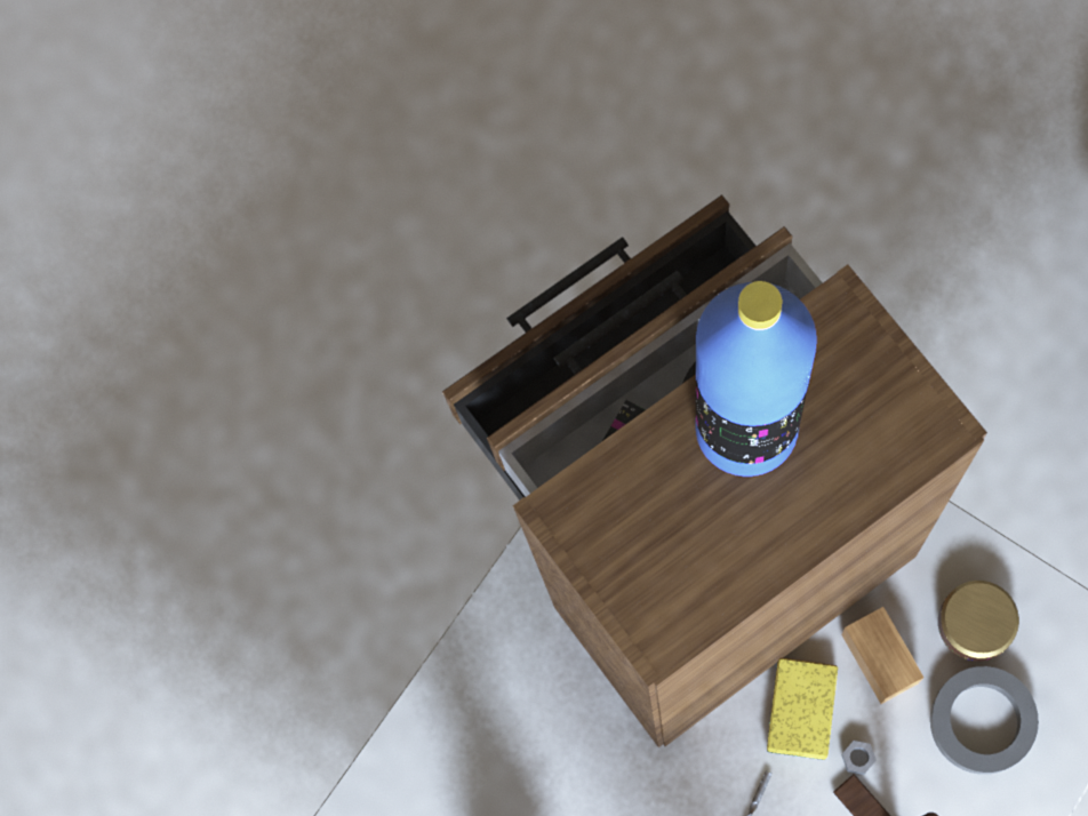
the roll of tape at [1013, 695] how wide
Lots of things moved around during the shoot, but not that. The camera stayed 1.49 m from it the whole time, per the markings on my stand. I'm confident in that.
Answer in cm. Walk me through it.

Distance from the camera ≈ 149.0 cm (given)
Endpoints: (946, 682), (1022, 758)
Span in pixels = √((1022 - 946)² + (758 - 682)²) = 107 px
Focal length ≈ 1810 px
True span = distance from the camera × span in pixels / focal length = 149.0 × 107 / 1810 = 8.8 cm
